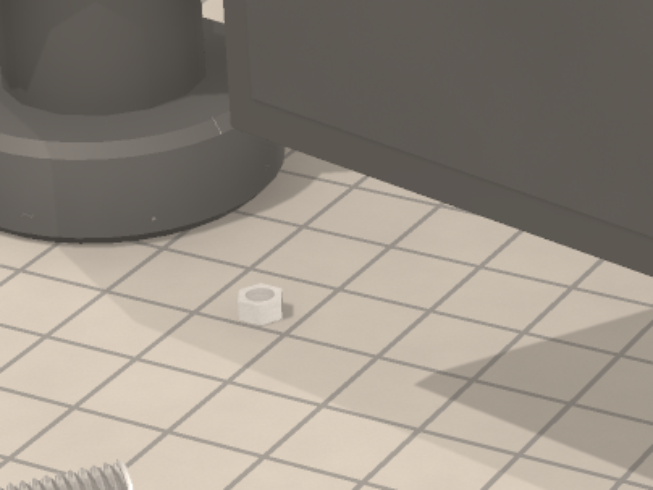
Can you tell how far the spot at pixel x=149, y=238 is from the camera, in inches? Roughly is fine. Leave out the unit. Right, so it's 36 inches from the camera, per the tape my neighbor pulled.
36
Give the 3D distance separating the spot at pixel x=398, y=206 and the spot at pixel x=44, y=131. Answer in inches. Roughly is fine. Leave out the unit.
4
